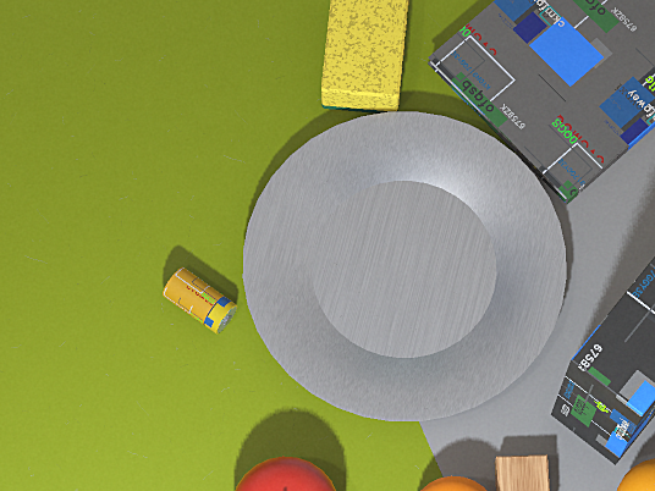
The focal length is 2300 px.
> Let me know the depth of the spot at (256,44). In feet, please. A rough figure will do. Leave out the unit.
6
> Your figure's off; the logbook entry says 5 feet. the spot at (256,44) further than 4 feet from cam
yes
